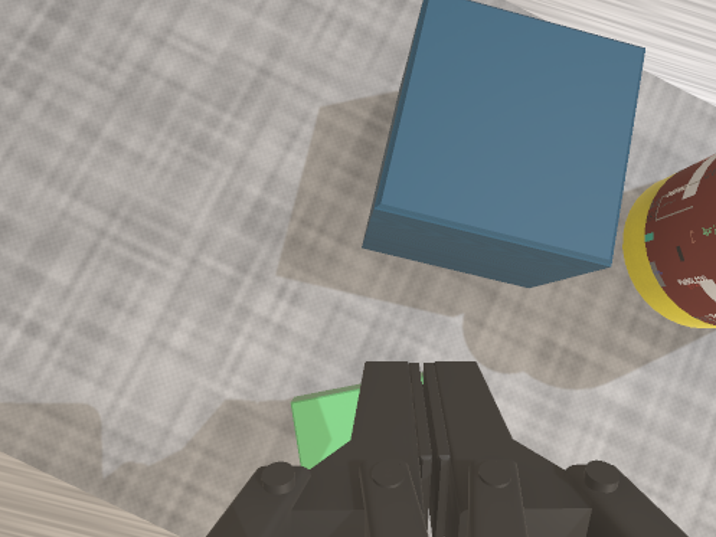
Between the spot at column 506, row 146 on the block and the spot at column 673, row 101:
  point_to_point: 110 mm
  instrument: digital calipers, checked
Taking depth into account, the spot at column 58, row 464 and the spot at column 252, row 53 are 145 mm apart.
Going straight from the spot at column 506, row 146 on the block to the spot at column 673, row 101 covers 110 mm.
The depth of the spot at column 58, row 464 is 171 mm.
